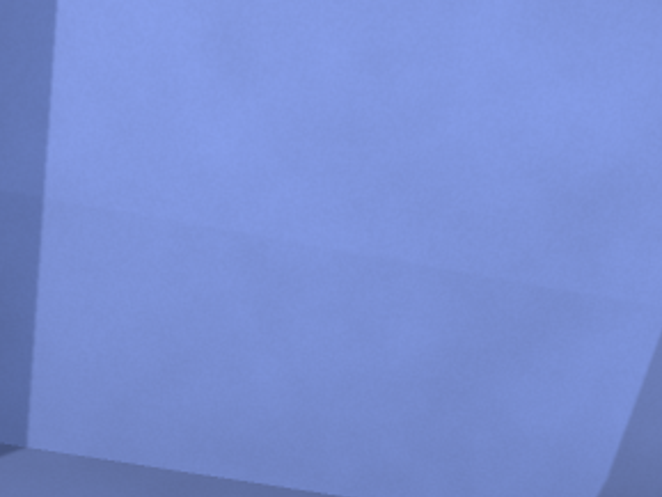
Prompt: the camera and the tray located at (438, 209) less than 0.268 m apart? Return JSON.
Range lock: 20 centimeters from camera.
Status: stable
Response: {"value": true}

